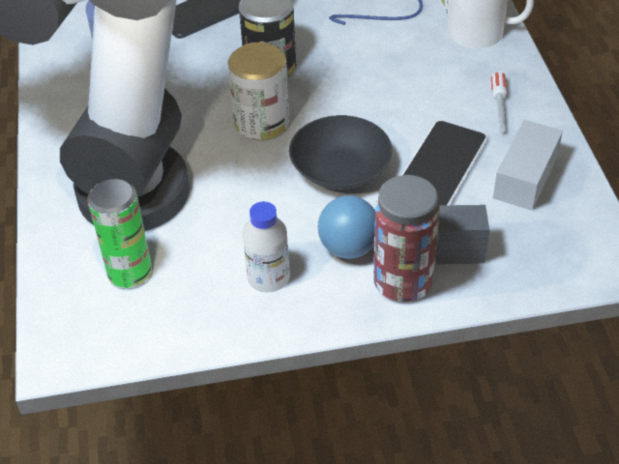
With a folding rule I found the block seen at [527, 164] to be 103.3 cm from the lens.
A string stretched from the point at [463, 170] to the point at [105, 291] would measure 37.8 cm.
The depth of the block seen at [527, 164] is 103.3 cm.
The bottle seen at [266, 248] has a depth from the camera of 93.4 cm.
